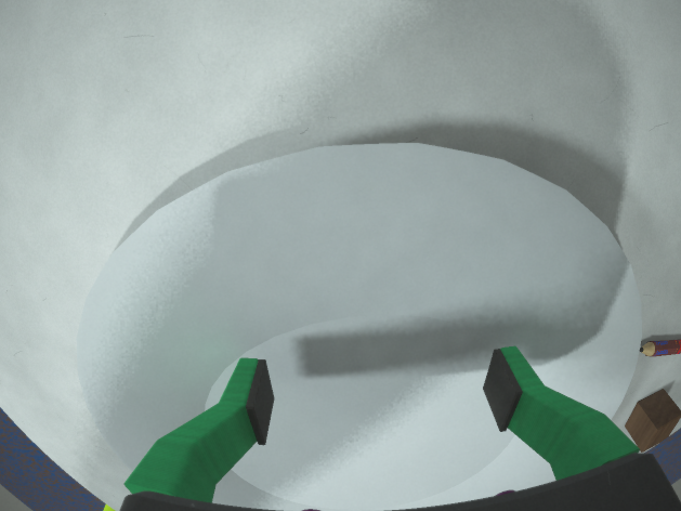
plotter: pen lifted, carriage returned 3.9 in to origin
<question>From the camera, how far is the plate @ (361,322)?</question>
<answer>The distance between the lens and the plate @ (361,322) is 4.3 in.</answer>
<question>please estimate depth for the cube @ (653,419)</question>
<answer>Along the camera's viewing axis, the cube @ (653,419) is 5.3 in out.</answer>
